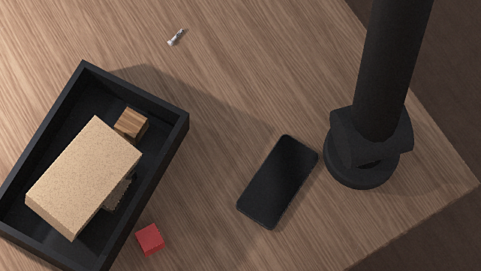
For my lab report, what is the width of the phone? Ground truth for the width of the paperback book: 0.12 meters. 0.08 meters
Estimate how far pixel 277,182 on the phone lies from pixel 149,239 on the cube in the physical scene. 0.23 meters
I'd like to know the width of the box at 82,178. 0.1 meters
